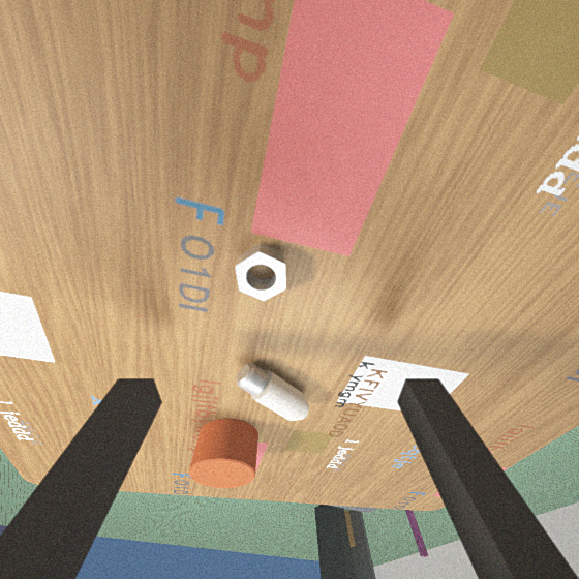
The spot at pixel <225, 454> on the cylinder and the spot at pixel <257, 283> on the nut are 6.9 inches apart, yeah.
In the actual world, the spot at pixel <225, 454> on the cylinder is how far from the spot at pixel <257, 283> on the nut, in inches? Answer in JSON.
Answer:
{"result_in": 6.9}
